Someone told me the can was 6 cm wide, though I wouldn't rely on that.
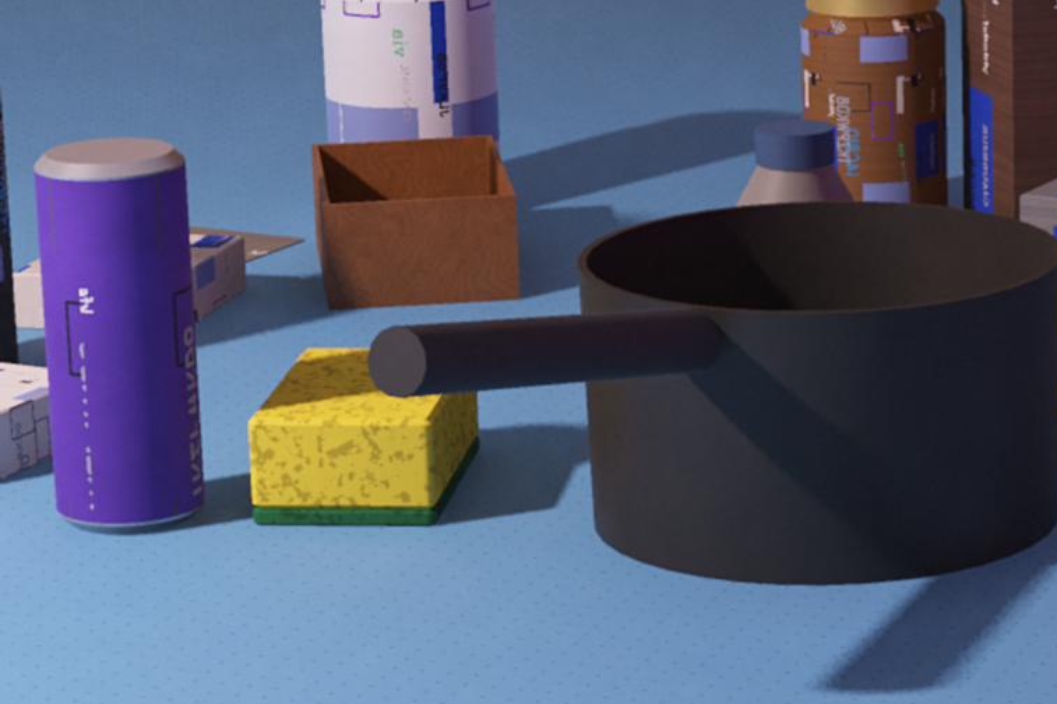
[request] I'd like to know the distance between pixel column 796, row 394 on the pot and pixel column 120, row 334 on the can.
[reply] Approx. 25 cm.
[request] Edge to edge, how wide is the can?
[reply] Approx. 5 cm.
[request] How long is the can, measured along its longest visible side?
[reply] Approx. 14 cm.
